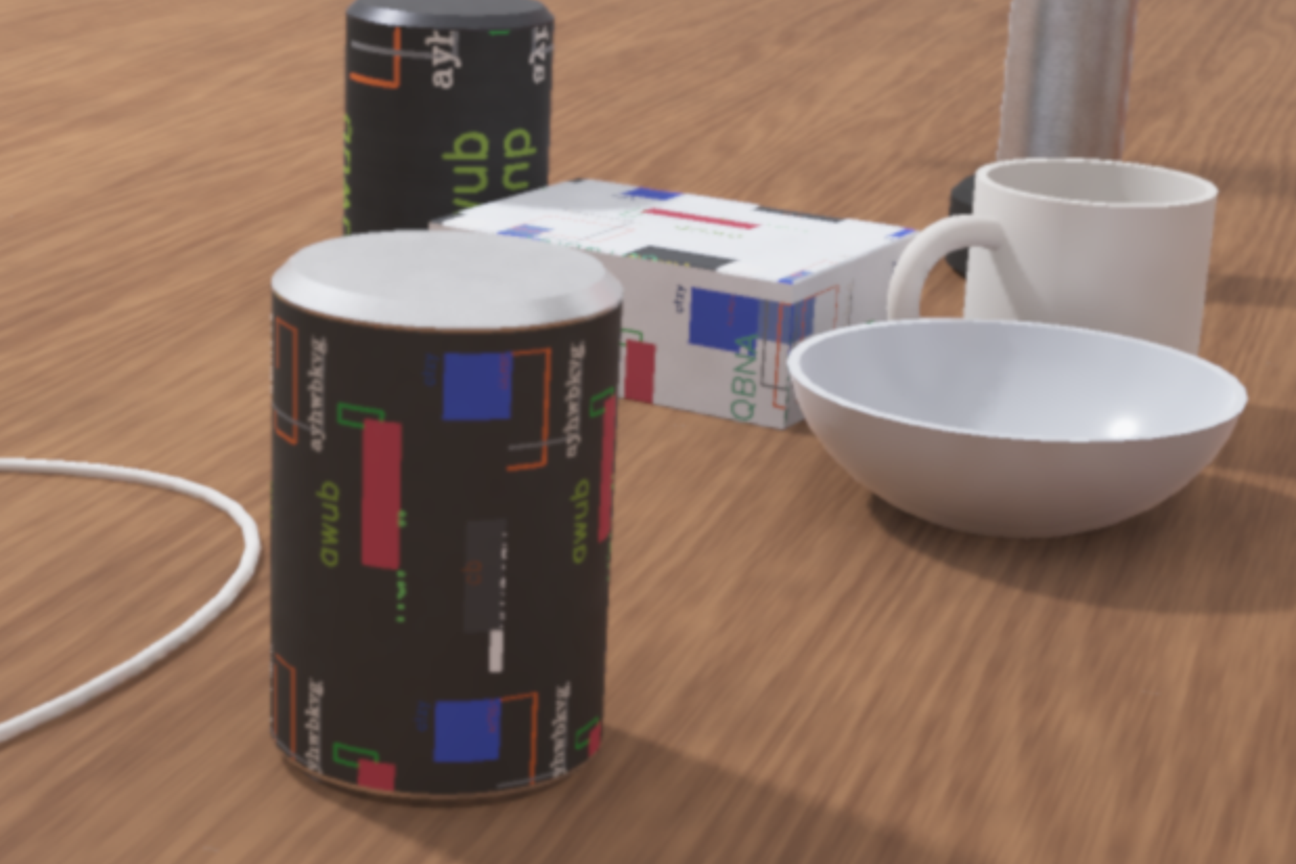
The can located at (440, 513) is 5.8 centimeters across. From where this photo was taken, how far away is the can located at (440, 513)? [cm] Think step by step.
Physical size: about 5.8 cm, as given
Endpoints: (270, 512), (611, 525)
Apparent size = sqrt((611 - 270)^2 + (525 - 512)^2) = 341 px
Focal length: about 2690 px
Depth = focal length * physical size / apparent size = 2690 * 5.8 / 341 = 45.8 cm
